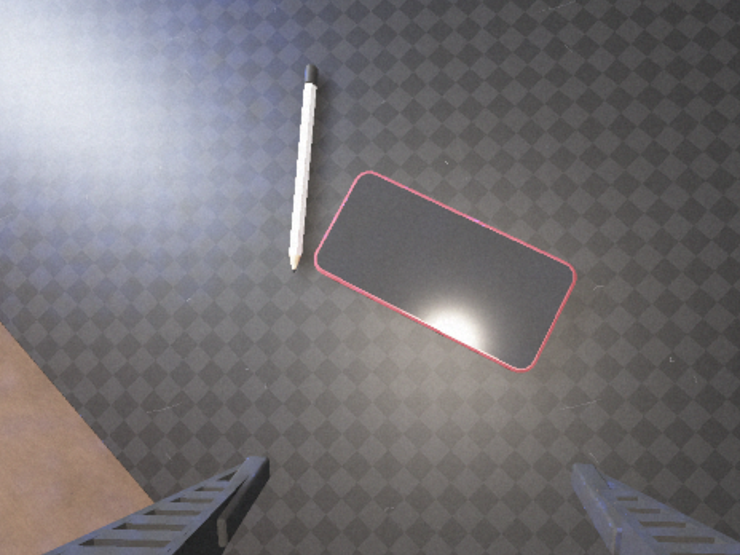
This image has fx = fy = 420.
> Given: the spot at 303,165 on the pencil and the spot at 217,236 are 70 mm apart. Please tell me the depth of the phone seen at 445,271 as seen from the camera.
237 mm from the camera.
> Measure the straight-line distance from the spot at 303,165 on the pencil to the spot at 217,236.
70 mm
